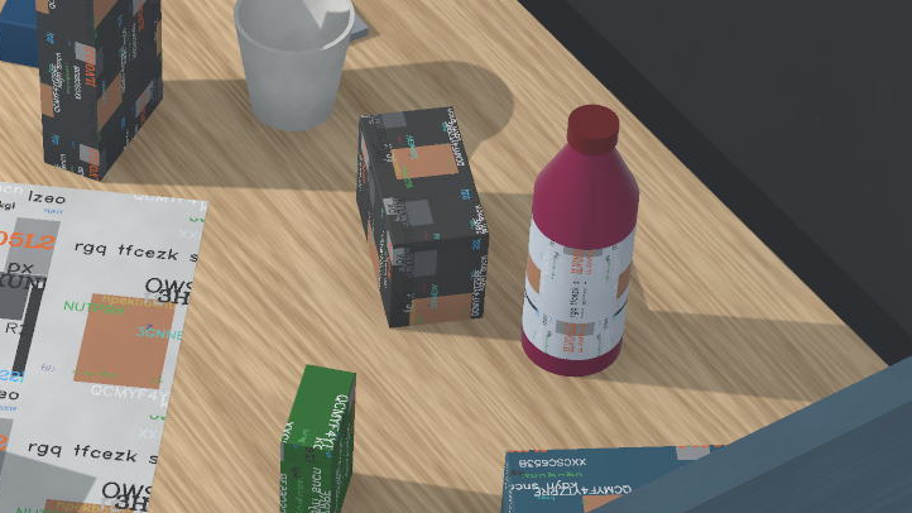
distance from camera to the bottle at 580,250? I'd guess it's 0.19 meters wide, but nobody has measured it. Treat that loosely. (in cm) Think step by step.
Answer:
Actual span ≈ 6.2 cm
Edge pixels: (529, 235), (633, 245)
Span in pixels = sqrt((633 - 529)^2 + (245 - 235)^2) = 104 px
Focal length ≈ 3570 px
Distance from the camera = focal length * actual span / span in pixels = 3570 * 6.2 / 104 = 212.8 cm
